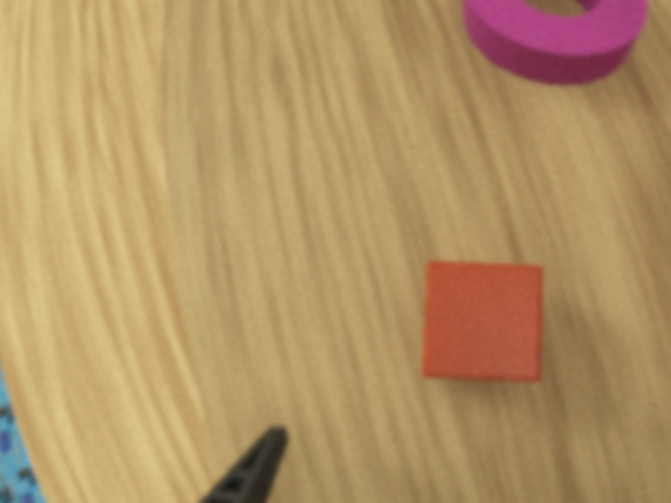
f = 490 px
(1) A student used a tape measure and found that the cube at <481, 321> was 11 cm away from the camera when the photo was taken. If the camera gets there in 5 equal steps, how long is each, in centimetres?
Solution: 2.2
